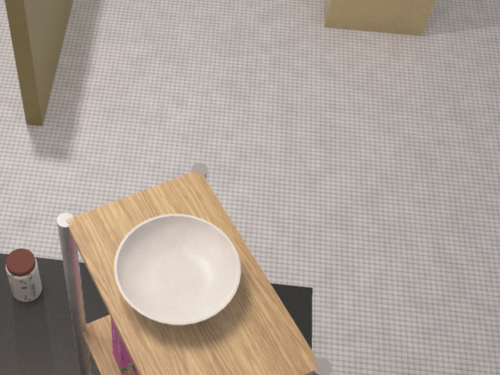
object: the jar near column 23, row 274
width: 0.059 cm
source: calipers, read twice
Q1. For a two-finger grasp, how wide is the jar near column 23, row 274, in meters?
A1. Roughly 0.059 m. The 0.059 cm figure must have the wrong number or unit.

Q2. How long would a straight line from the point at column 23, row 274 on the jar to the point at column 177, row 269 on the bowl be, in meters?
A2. 0.661 m.

